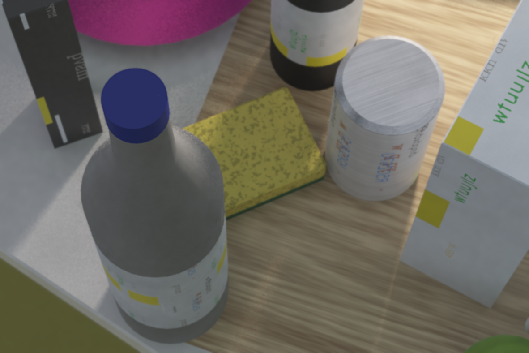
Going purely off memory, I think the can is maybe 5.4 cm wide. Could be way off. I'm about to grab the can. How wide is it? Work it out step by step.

Distance ≈ 78.8 cm
Edge pixels: (331, 107), (433, 129)
Size in the image = √((433 − 331)² + (129 − 107)²) = 104 px
Focal length ≈ 1290 px
True size = distance × size in the image ÷ focal length = 78.8 × 104 ÷ 1290 = 6.4 cm
